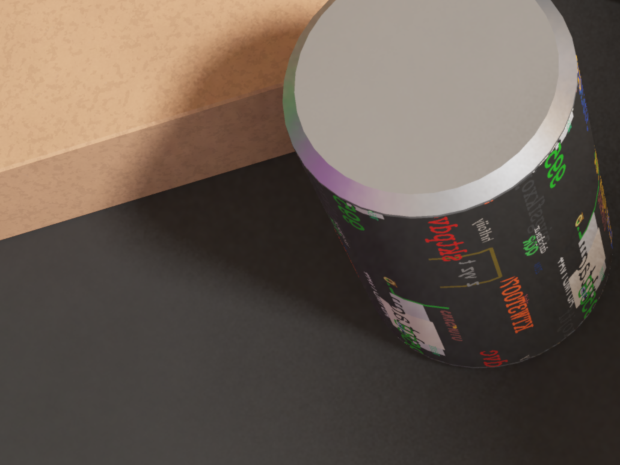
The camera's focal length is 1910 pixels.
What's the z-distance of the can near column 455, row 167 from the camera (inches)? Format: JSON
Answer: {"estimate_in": 18}
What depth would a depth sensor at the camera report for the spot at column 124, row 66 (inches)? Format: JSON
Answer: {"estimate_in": 23}
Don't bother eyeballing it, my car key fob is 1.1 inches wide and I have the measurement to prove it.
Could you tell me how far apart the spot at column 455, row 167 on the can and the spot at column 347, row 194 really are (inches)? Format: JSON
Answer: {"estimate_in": 1}
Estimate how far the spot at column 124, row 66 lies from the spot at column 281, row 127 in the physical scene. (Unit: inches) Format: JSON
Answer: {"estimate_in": 2}
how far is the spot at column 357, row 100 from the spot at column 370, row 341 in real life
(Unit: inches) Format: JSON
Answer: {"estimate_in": 4}
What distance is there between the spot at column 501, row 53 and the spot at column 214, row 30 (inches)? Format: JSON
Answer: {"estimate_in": 5}
